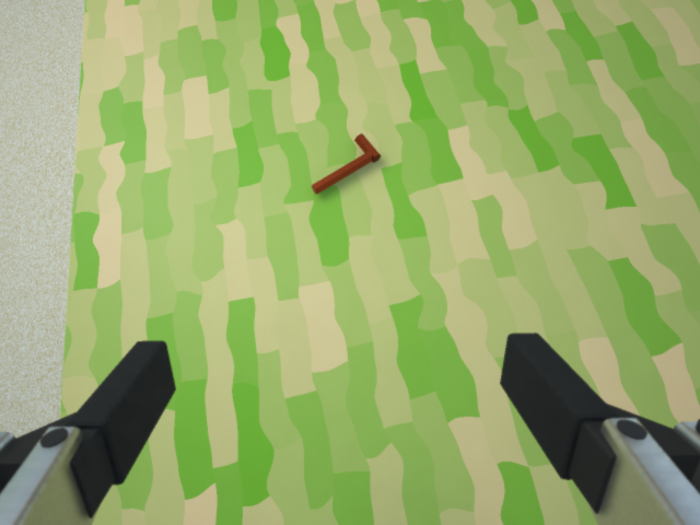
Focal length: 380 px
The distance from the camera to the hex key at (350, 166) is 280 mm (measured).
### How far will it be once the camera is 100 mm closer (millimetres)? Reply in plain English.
It works out to 180 mm.

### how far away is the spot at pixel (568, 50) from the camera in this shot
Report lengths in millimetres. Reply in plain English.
That's 325 mm.

